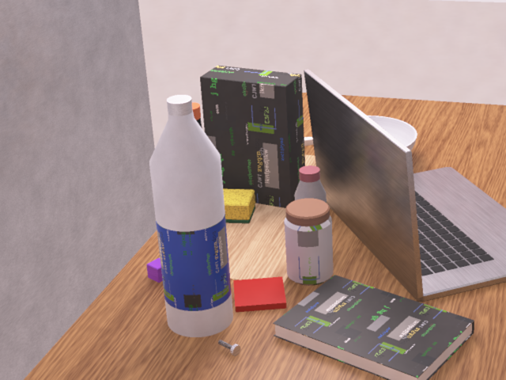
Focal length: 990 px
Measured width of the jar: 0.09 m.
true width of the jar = 0.09 m.
